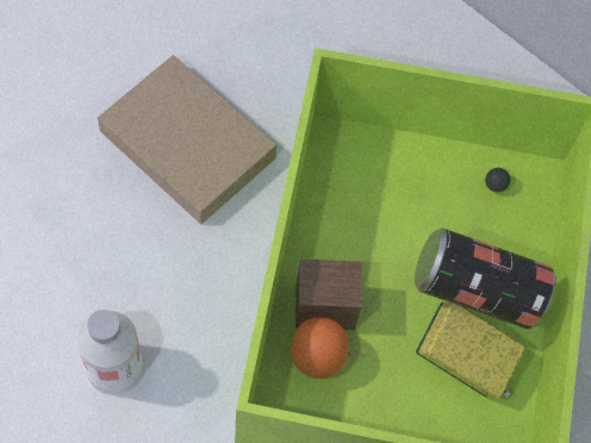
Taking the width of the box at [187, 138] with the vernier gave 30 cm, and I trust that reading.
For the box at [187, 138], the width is 30 cm.
